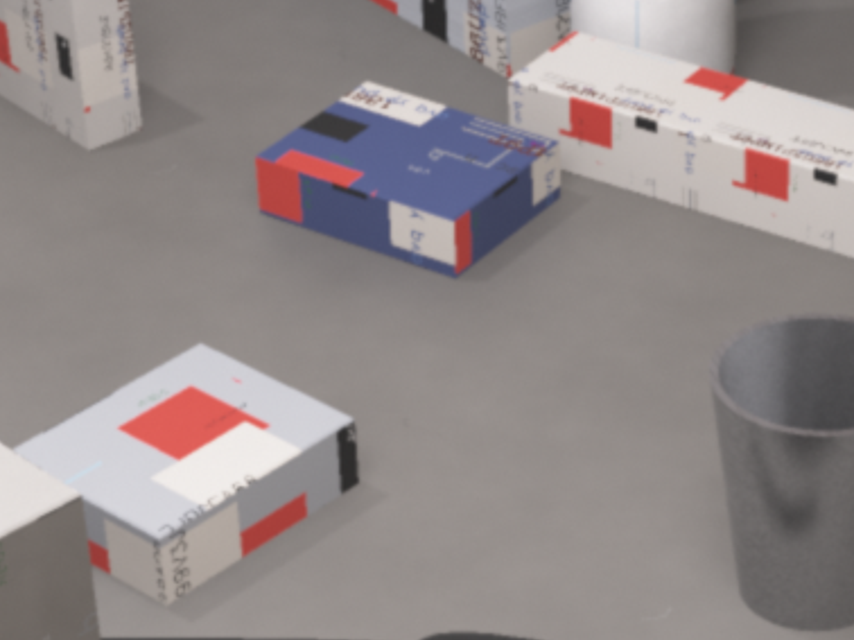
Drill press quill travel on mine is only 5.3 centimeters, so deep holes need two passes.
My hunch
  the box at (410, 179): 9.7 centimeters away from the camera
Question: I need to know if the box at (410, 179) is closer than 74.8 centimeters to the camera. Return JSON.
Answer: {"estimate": false}

